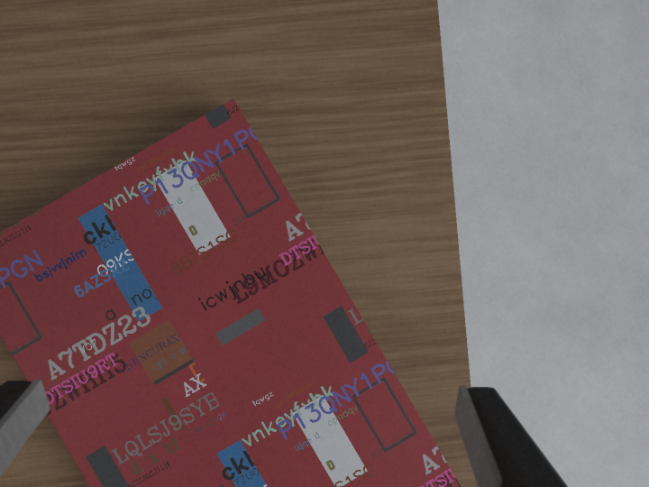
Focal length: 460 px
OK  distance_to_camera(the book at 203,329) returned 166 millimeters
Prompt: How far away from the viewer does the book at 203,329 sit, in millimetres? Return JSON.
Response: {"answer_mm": 166}

